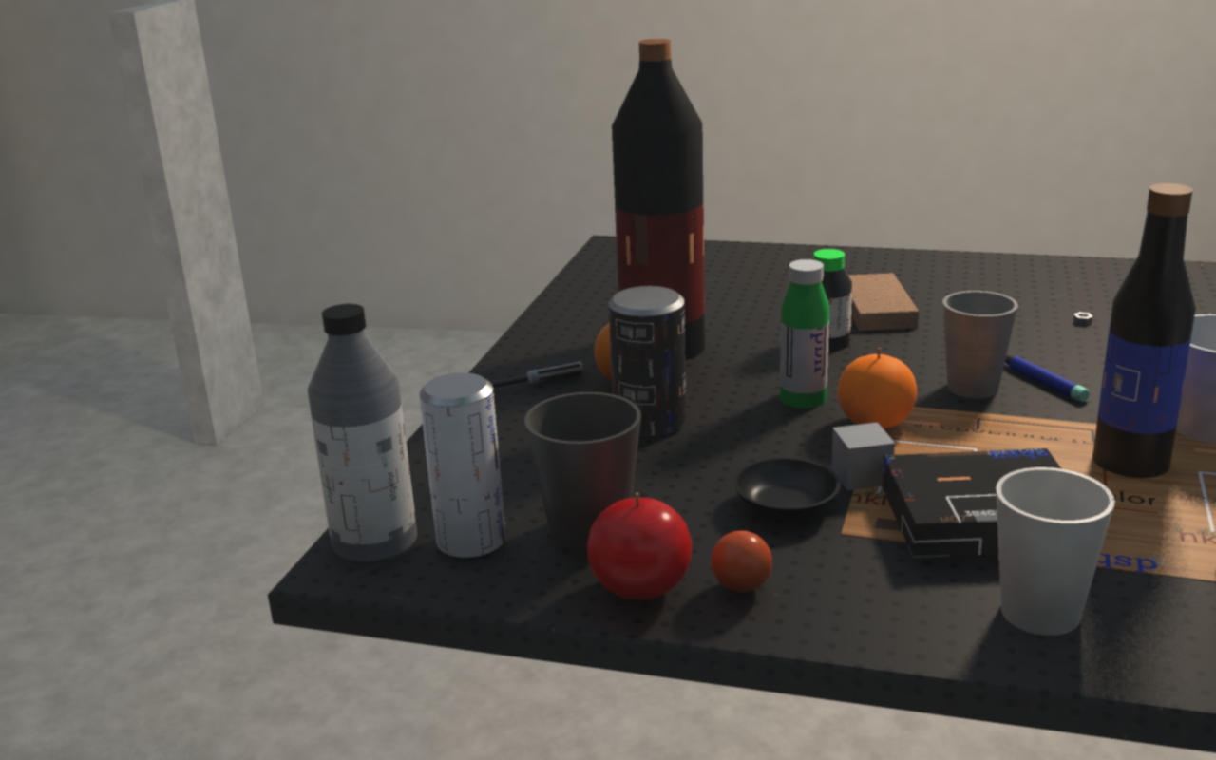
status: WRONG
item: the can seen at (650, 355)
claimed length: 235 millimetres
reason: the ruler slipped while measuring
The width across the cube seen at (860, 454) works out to 41 millimetres.
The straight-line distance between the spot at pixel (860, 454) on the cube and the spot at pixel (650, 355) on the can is 199 millimetres.
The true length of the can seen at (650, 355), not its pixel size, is 133 millimetres.
